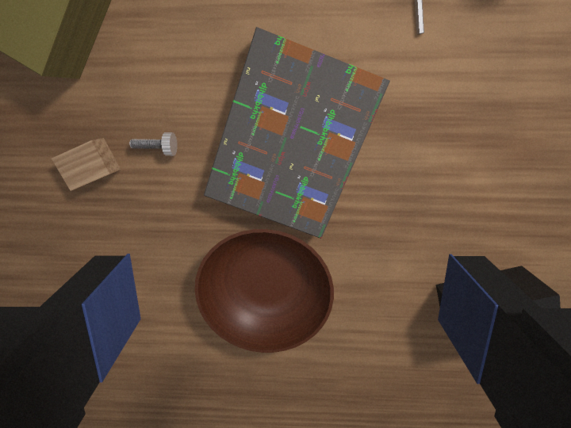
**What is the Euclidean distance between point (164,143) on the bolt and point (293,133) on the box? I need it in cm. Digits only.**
10.5

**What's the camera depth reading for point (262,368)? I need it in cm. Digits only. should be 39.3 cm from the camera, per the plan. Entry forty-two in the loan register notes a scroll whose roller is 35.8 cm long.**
38.5

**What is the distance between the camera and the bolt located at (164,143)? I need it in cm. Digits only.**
29.8

